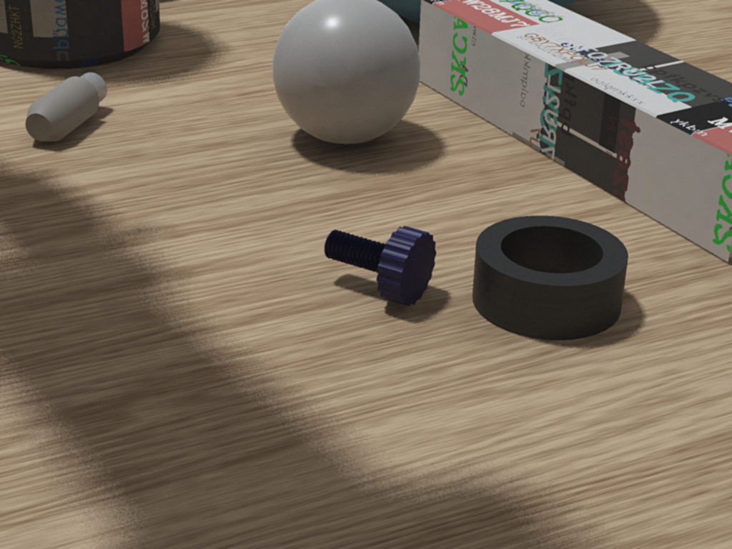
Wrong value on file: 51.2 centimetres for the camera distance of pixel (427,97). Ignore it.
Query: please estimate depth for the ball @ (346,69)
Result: 50 centimetres
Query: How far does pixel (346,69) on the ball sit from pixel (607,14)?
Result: 24.2 centimetres
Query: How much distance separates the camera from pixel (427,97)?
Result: 58.5 centimetres
